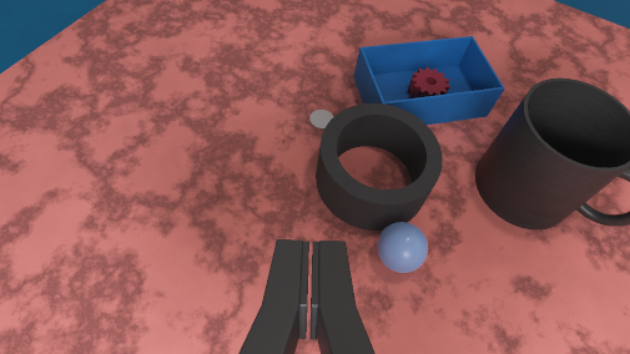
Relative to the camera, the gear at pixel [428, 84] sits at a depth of 44 cm.
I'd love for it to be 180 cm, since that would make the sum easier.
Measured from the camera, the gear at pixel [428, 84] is 44 cm away.
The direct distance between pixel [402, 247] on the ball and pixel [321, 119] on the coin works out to 16 cm.
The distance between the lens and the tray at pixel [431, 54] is 46 cm.
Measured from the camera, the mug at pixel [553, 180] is 33 cm away.
